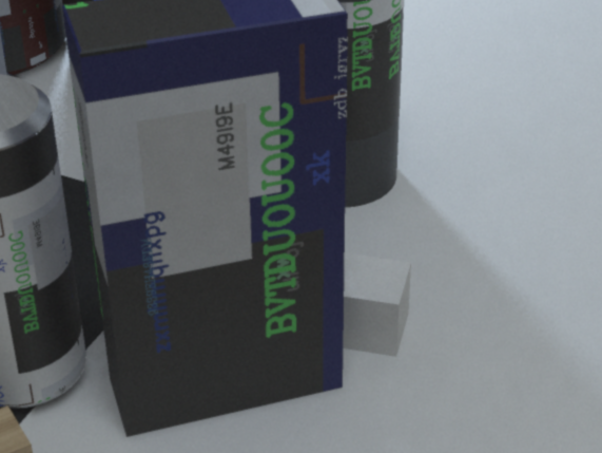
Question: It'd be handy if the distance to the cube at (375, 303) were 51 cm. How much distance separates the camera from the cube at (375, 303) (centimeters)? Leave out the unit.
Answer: 56.5

